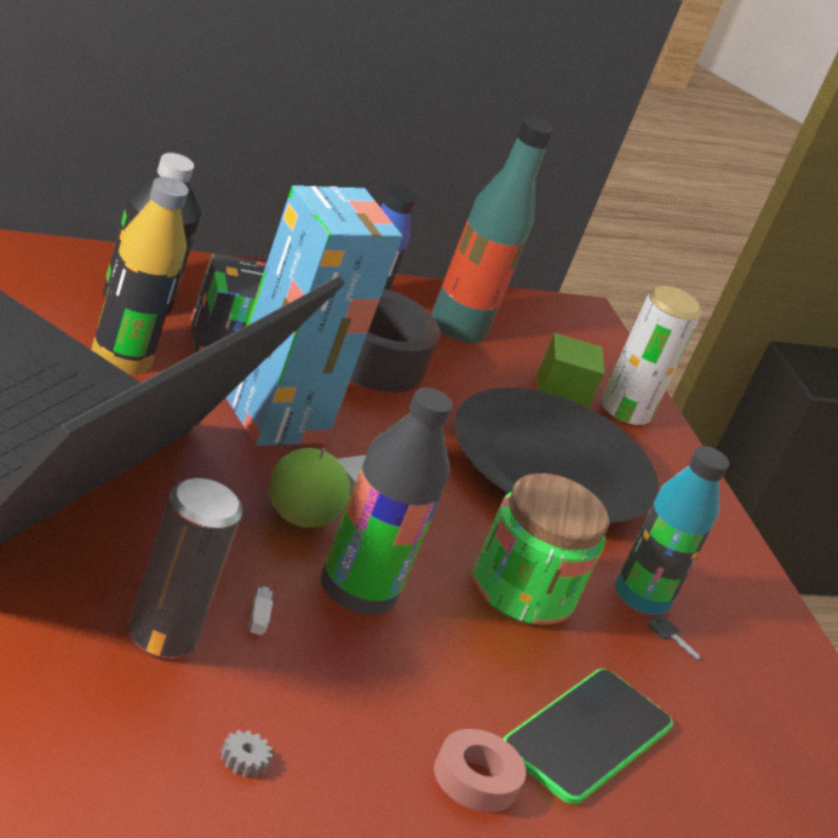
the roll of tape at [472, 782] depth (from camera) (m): 1.43
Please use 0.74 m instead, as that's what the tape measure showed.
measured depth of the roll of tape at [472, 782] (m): 0.74
